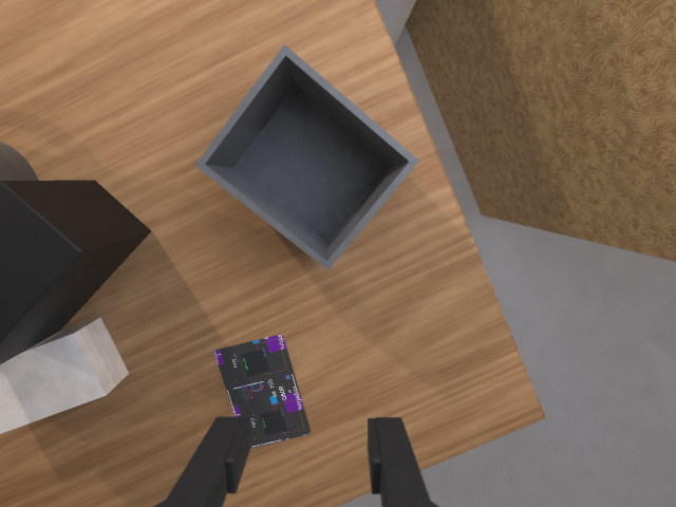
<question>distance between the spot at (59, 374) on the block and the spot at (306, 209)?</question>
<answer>Approximately 20.1 centimeters.</answer>
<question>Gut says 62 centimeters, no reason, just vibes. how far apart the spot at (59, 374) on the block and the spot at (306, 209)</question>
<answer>Approximately 20.1 centimeters.</answer>
